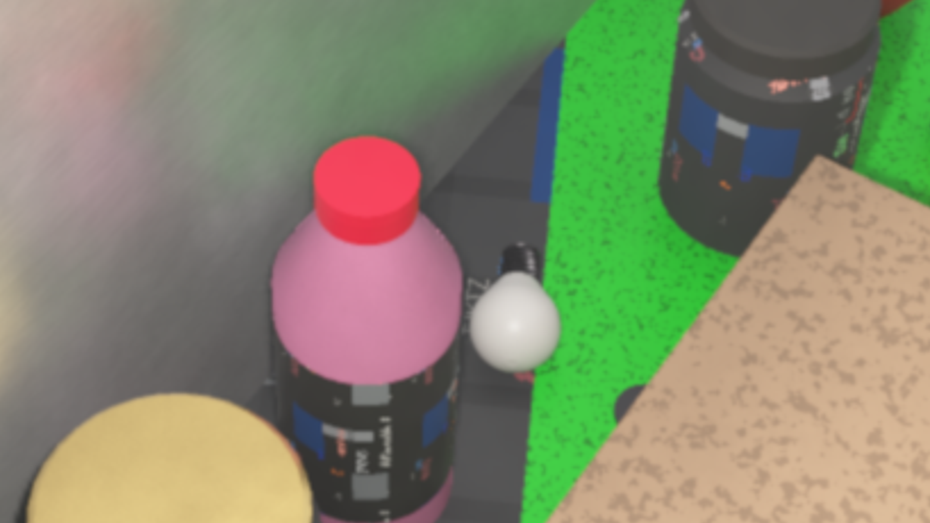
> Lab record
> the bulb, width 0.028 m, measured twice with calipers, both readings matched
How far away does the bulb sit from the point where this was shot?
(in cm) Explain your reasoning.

True size ≈ 2.8 cm (given)
Edges: (474, 308), (555, 308)
Size in pixels = 555 - 474 = 81 px
Focal length ≈ 2370 px
Depth = focal length * true size / size in pixels = 2370 * 2.8 / 81 = 81.9 cm
